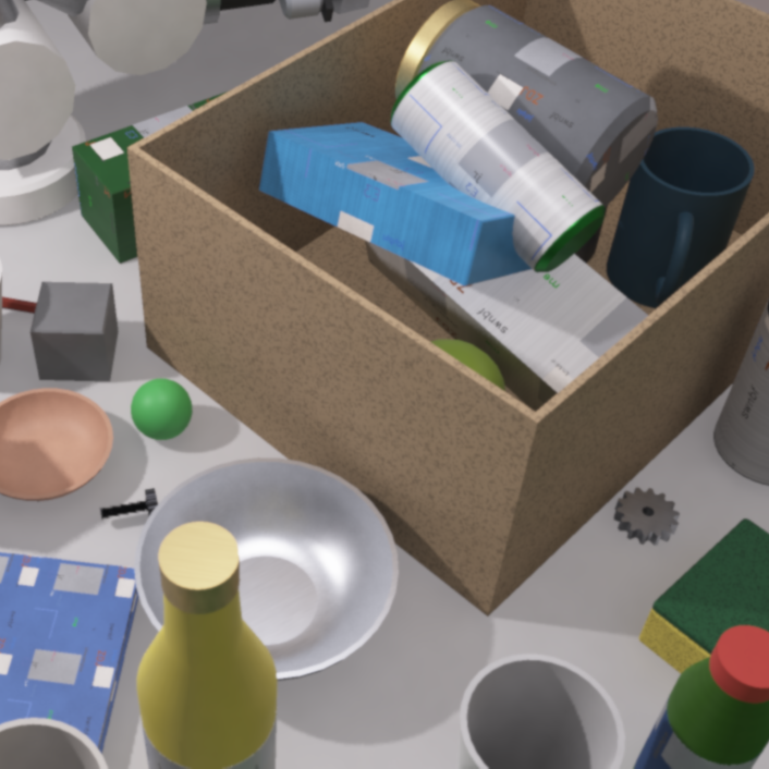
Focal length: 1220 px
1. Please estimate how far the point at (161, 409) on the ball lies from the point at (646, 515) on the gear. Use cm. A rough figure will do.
30 cm.
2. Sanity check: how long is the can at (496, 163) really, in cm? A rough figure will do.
14 cm.
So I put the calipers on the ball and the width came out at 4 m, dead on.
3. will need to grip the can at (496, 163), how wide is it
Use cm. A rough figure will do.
5 cm.
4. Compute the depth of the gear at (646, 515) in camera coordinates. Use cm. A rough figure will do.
73 cm.
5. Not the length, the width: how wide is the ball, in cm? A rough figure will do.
4 m can't be right. It looks like about 4 cm.
